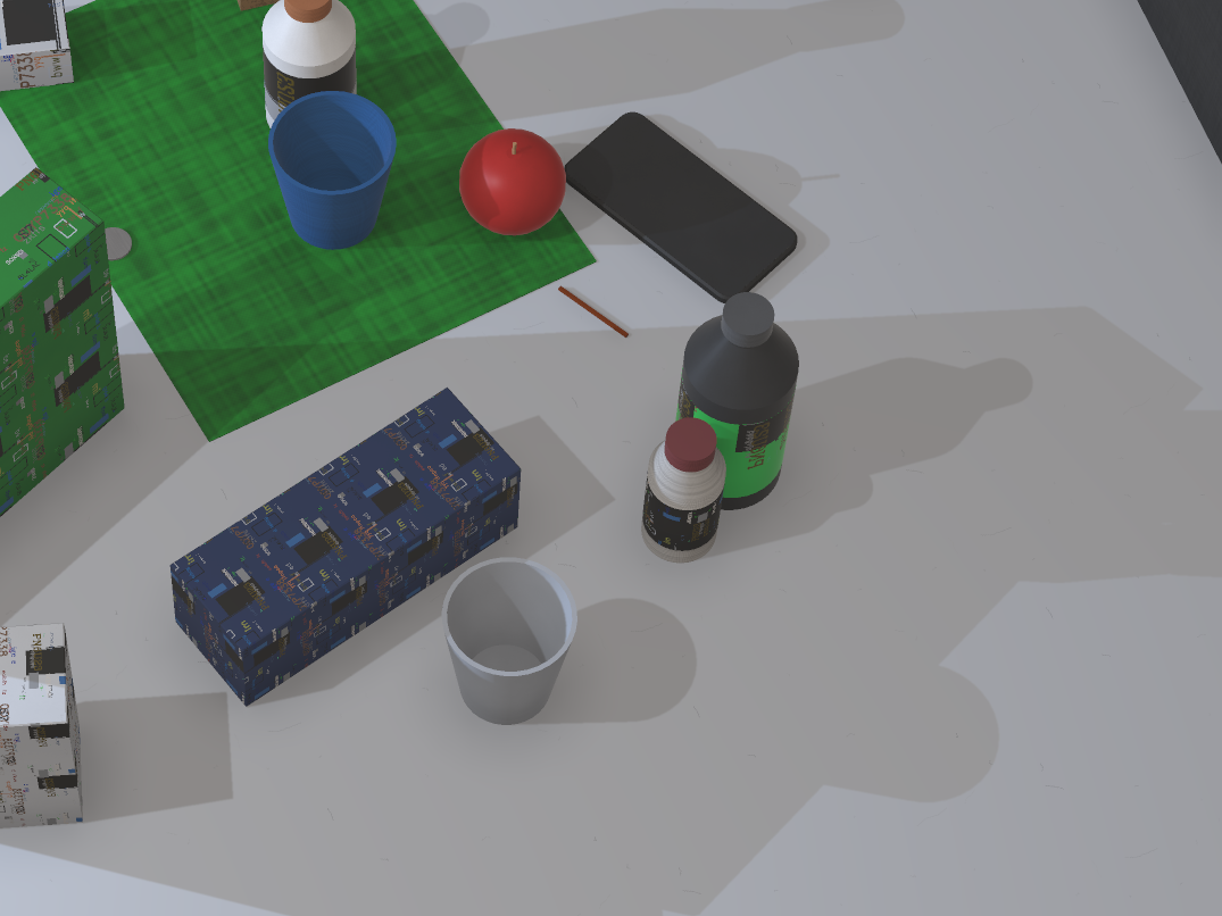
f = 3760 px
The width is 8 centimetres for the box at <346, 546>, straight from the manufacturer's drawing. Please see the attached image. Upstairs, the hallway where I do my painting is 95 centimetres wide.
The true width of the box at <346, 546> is 8 centimetres.
